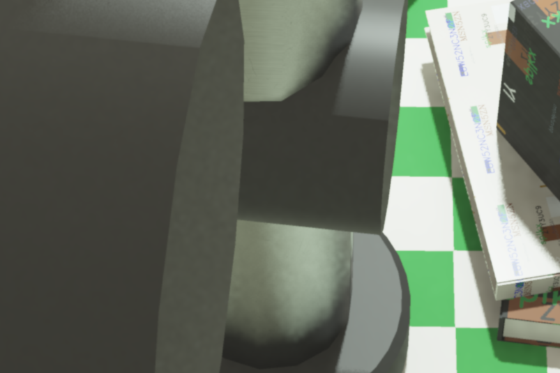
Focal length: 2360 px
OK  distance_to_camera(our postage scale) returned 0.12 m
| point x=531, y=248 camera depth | 1.016 m. |
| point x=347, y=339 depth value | 0.992 m. |
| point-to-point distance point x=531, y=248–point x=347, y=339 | 0.092 m. |
